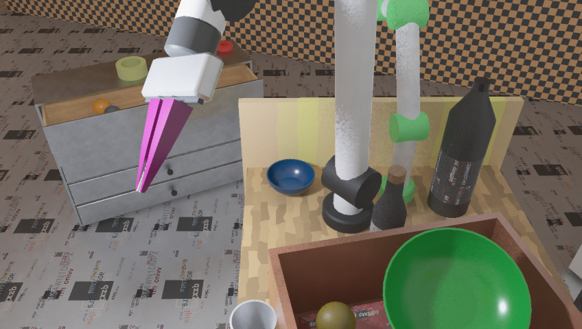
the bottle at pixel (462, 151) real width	8.5 cm
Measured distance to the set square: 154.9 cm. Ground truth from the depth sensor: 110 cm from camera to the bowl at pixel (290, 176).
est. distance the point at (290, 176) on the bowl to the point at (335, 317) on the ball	49.6 cm
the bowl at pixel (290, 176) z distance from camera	110 cm
